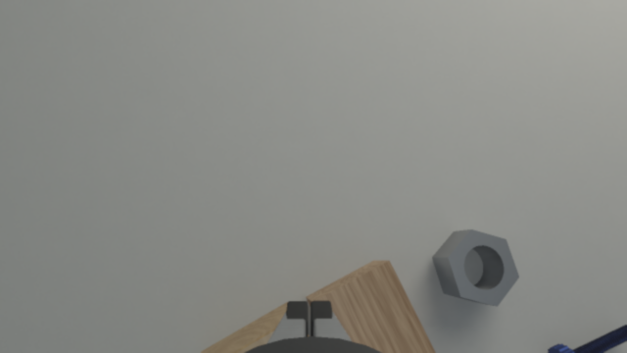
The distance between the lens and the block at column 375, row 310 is 19.9 centimeters.
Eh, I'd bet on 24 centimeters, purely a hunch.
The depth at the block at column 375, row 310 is 19.9 centimeters.
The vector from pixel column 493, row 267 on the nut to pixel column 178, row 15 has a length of 24.7 centimeters.
